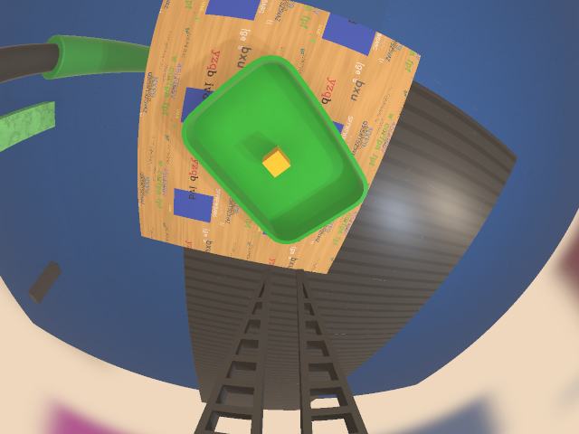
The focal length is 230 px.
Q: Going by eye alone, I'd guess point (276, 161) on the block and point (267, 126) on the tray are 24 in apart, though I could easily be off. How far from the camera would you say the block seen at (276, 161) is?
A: 13.2 in
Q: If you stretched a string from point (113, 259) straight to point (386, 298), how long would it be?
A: 75.2 in
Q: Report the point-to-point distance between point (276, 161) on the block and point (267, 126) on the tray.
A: 2.3 in
